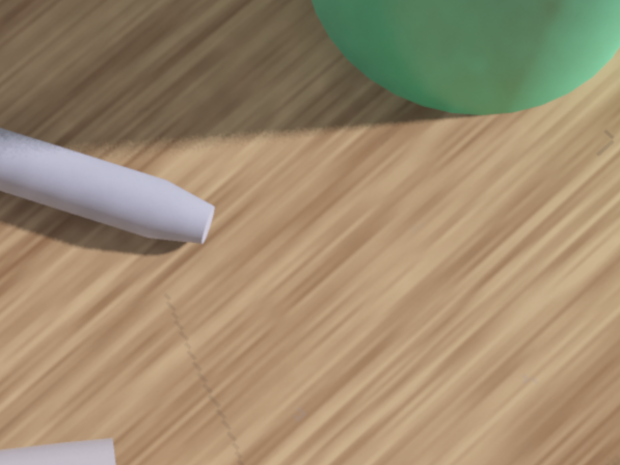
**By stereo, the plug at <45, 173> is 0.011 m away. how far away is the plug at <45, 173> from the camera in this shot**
I think there's been a mix-up: it looks like 0.318 m, not 0.011 m.

